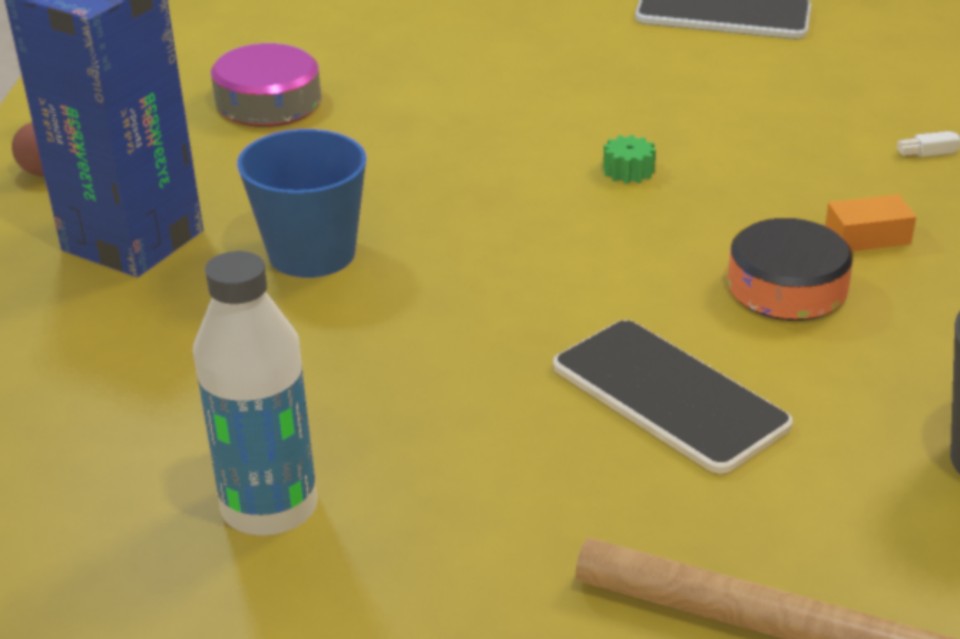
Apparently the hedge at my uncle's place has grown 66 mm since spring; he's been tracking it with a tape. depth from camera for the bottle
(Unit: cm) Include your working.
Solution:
Physical span ~ 5.4 cm
Edge pixels: (200, 398), (304, 386)
Span in pixels = sqrt((304 - 200)**2 + (398 - 386)**2) = 105 px
Focal length ~ 1570 px
Depth = focal length * physical span / span in pixels = 1570 * 5.4 / 105 = 80.7 cm
